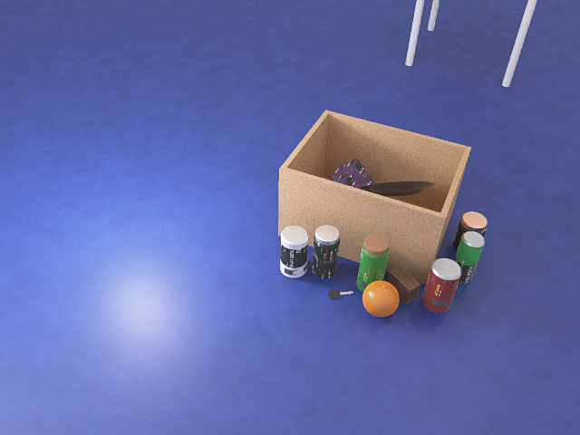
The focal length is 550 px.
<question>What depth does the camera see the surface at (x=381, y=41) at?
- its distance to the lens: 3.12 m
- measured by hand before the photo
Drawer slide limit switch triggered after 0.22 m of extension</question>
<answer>That's given as 3.12 m.</answer>
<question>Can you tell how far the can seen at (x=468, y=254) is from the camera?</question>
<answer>Depth: 1.68 m.</answer>
